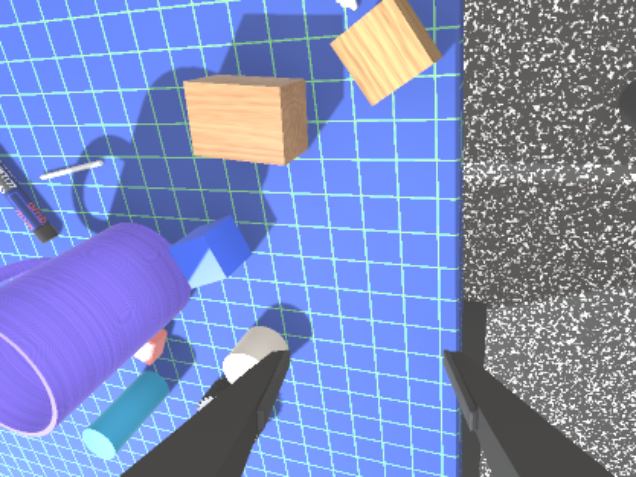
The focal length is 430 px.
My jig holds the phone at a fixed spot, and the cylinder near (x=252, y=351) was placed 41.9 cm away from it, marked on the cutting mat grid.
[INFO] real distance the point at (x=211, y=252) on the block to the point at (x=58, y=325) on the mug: 11.5 cm.
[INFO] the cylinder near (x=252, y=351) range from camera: 41.9 cm.
